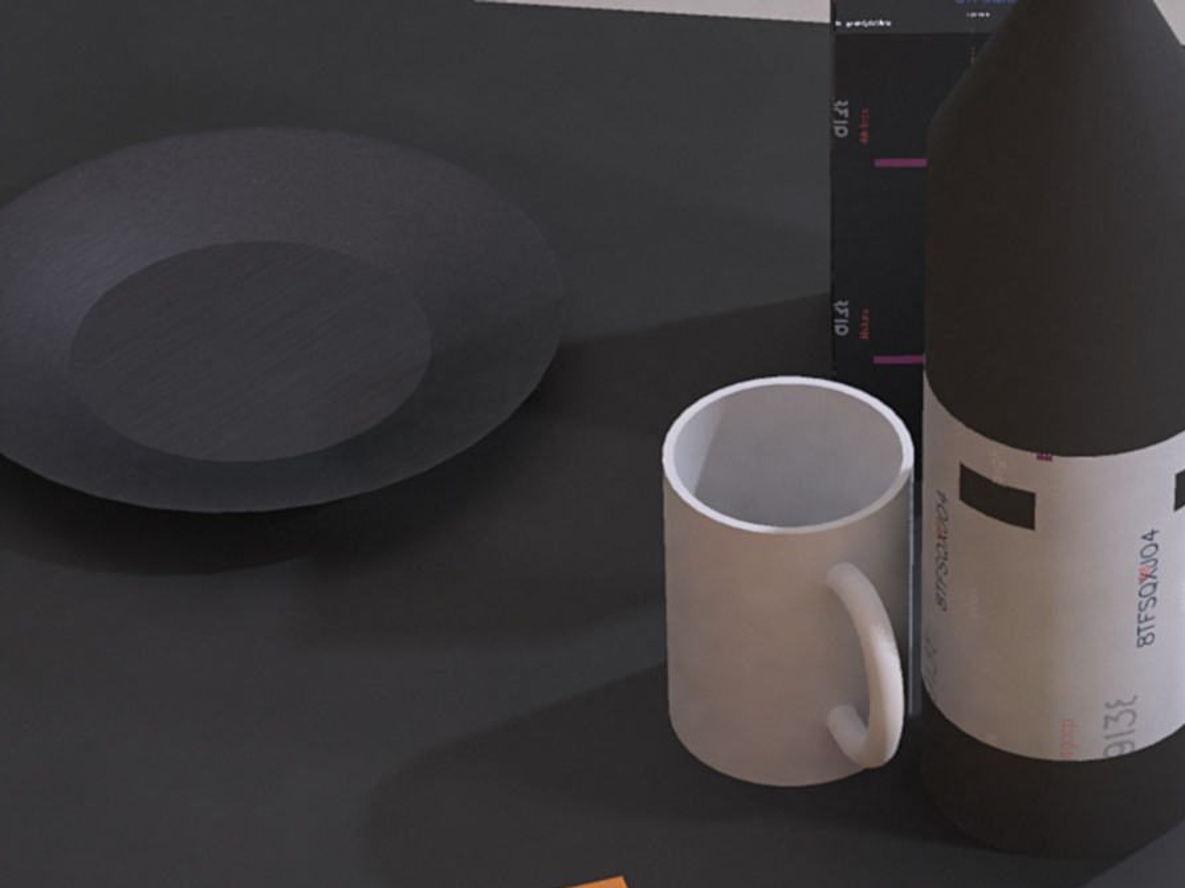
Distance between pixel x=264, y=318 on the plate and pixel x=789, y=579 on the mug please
about 0.3 meters

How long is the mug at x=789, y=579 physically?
about 0.12 meters

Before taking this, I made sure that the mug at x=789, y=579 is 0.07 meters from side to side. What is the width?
0.07 meters

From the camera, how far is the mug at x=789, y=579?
about 1.72 meters

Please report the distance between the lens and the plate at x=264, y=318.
about 1.93 meters

